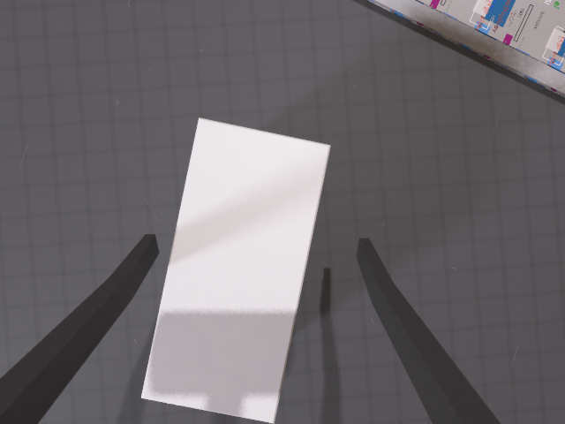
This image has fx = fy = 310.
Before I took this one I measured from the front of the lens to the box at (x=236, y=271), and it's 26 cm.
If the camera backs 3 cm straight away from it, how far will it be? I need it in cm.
29 cm
